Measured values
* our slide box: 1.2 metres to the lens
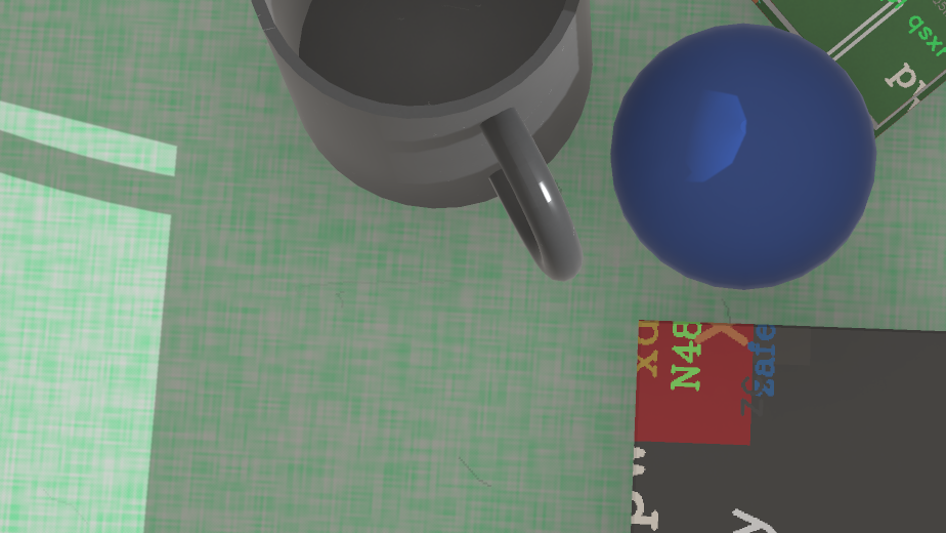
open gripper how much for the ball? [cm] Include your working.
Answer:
Depth ≈ 83.7 cm
Opposite edges: (618, 114), (867, 198)
Apparent size = √((867 − 618)² + (198 − 114)²) = 263 px
Focal length ≈ 3390 px
Real size = depth × apparent size ÷ focal length = 83.7 × 263 ÷ 3390 = 6.5 cm
